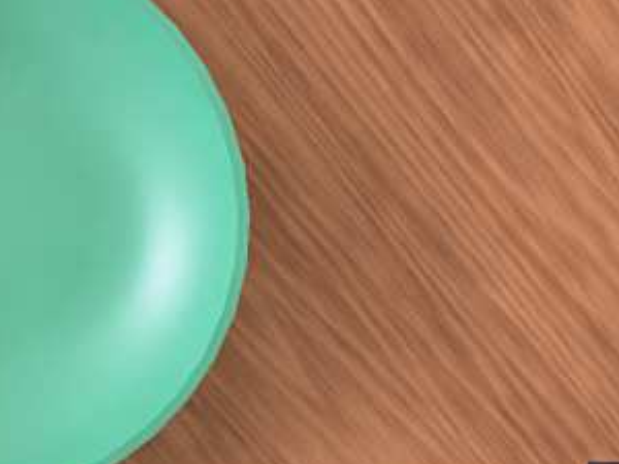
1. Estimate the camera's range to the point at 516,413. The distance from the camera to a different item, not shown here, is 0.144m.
0.249m.
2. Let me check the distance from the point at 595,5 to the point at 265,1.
0.098m.
